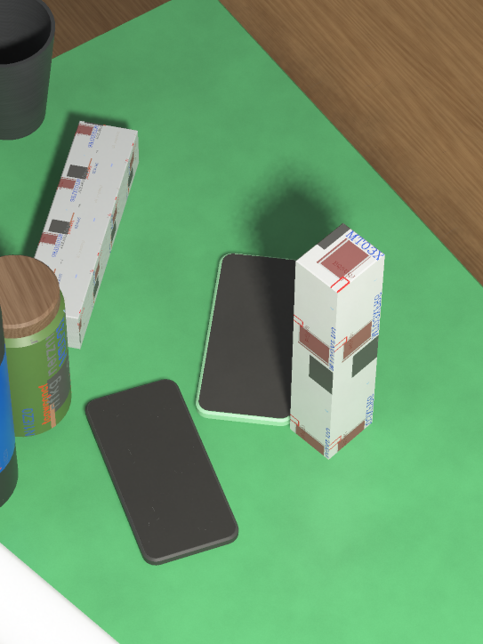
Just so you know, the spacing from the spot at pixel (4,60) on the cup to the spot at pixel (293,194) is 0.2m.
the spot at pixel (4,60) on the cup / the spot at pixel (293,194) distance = 0.2m
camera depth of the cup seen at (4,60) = 1.74m
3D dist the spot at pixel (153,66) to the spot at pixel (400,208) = 0.19m
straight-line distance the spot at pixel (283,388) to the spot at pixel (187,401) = 0.06m
